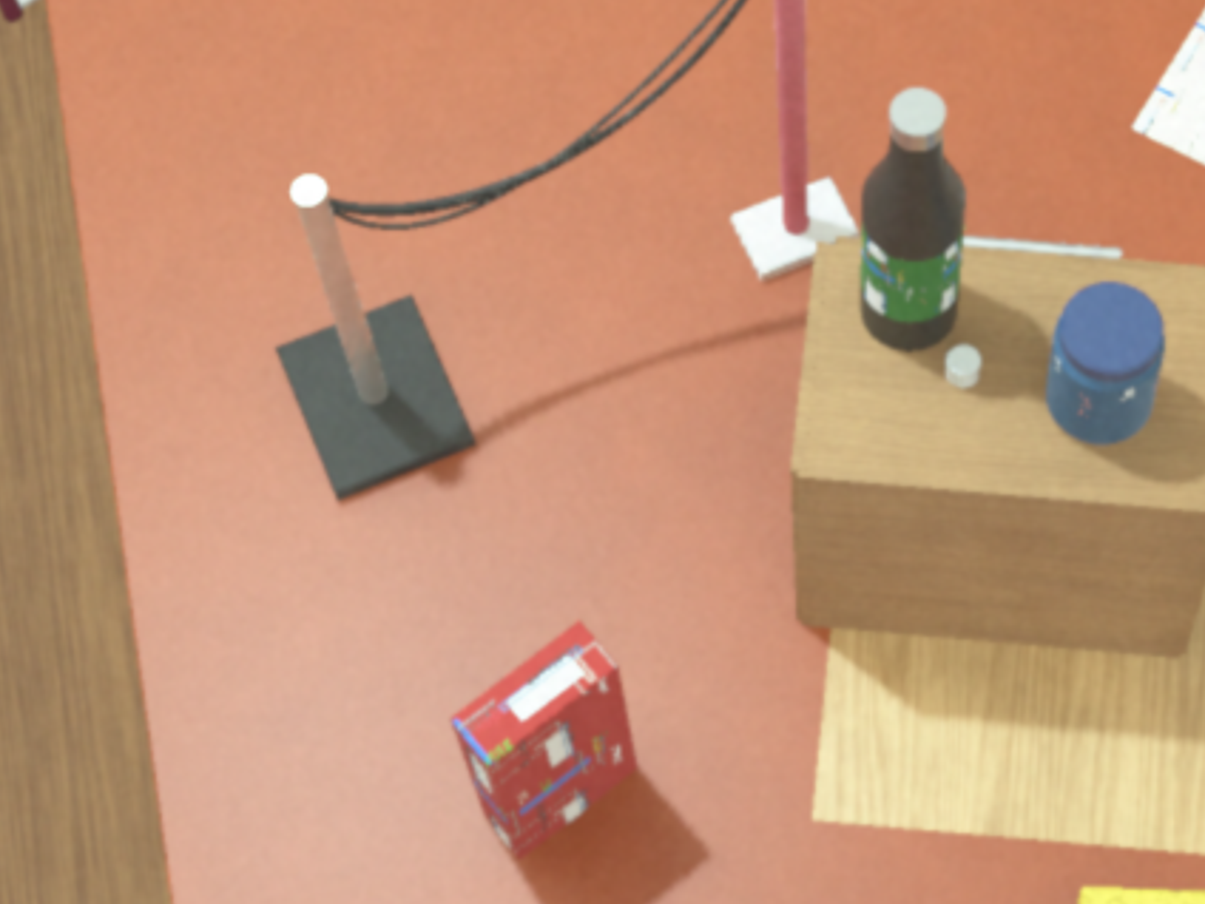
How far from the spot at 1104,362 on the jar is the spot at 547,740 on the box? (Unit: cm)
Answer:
Straight line: 41cm.
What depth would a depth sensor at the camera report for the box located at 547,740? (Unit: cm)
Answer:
174cm from the camera.
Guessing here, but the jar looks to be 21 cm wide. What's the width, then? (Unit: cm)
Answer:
Approximately 6cm.
